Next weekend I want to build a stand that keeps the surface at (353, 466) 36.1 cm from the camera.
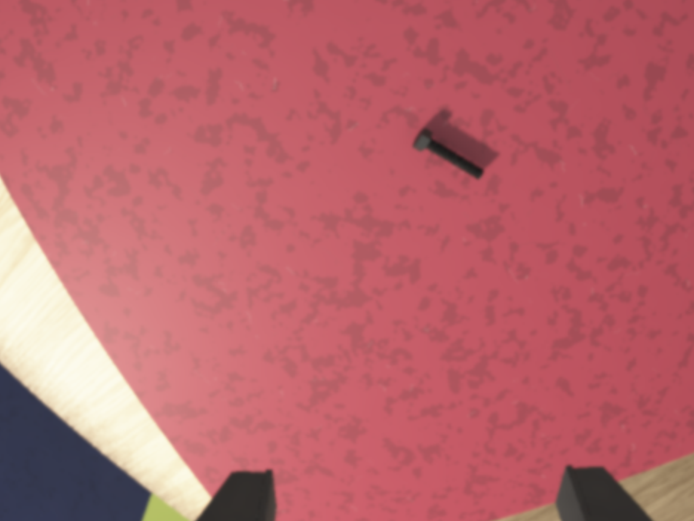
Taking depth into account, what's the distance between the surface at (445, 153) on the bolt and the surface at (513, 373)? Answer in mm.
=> around 134mm
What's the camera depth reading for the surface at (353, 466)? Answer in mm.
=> around 373mm
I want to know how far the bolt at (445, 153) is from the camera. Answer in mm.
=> around 276mm
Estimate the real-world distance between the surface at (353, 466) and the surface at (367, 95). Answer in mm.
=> around 221mm
